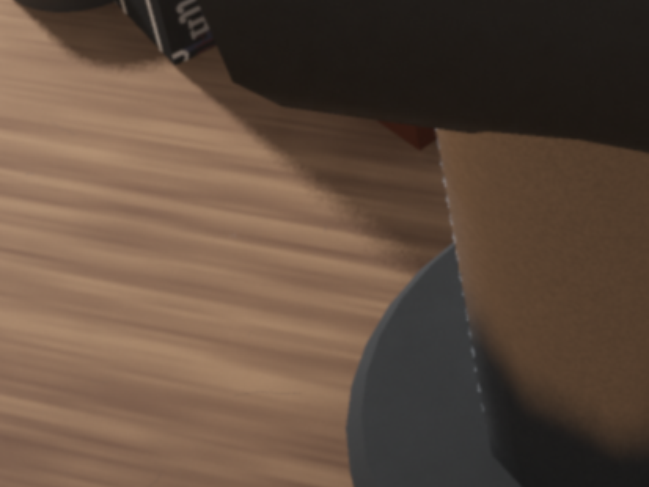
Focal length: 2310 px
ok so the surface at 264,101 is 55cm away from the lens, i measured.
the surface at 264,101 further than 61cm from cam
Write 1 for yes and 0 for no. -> 0
